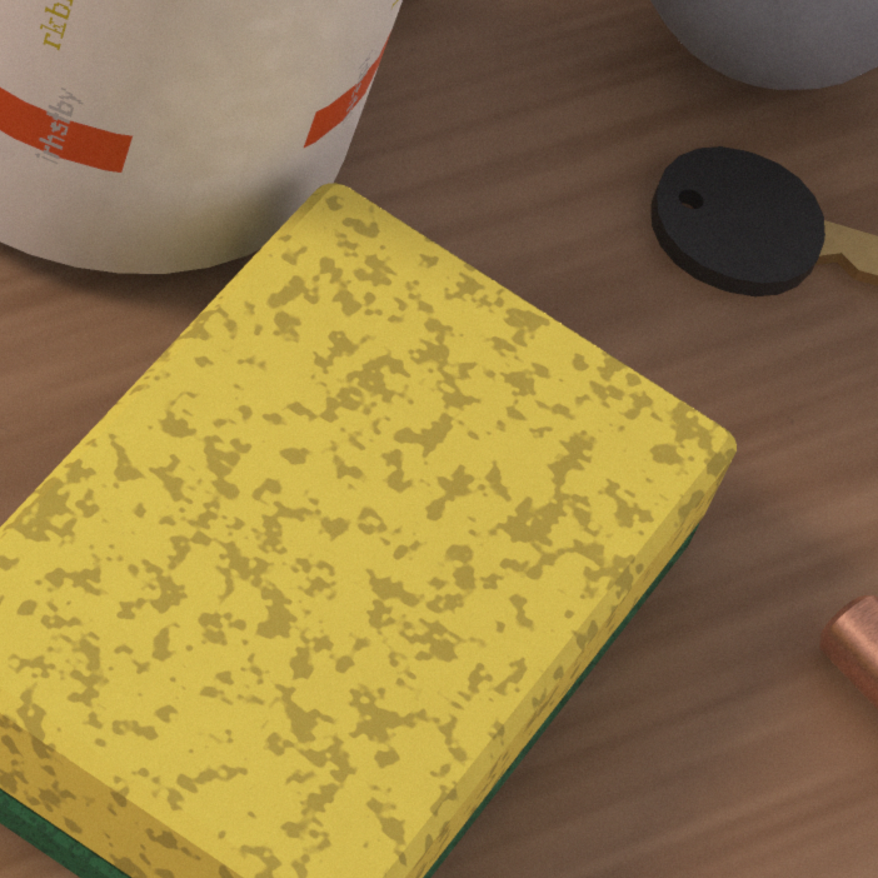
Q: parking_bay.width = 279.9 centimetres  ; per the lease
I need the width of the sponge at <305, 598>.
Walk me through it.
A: Distance from the camera ≈ 60.1 cm
Endpoints: (96, 424), (524, 756)
Size in the image = √((524 - 96)² + (756 - 424)²) = 542 px
Focal length ≈ 4450 px
Physical size = distance from the camera · size in the image / focal length = 60.1 · 542 / 4450 = 7.3 cm
